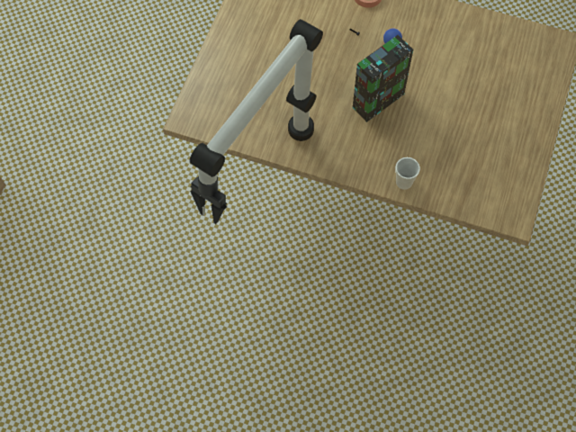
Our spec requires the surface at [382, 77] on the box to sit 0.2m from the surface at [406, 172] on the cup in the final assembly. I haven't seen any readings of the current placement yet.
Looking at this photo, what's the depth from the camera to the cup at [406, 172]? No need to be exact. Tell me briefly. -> Looks like 2.4m.
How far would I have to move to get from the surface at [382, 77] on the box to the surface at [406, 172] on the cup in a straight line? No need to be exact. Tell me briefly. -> ~0.3m
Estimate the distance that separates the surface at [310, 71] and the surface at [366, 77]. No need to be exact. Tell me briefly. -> About 0.2m, straight-line.
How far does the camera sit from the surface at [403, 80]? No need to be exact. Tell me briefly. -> I'd estimate 2.5m.
